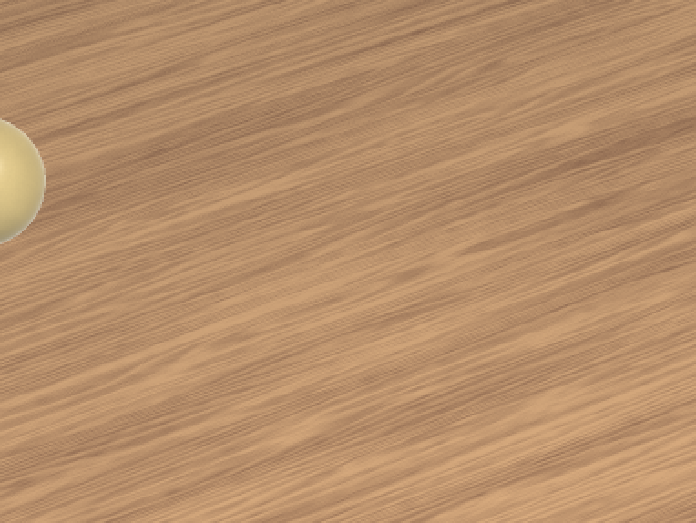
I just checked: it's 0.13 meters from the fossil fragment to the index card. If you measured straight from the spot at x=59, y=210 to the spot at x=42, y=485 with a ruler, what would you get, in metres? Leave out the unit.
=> 0.28
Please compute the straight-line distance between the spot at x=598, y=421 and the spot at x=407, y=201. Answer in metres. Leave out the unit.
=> 0.25
